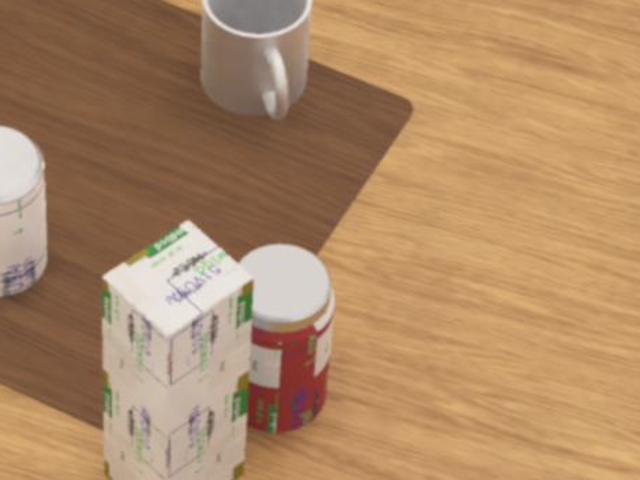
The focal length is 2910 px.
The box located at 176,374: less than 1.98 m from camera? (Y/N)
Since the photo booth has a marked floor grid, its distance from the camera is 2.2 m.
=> N
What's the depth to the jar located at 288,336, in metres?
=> 2.32
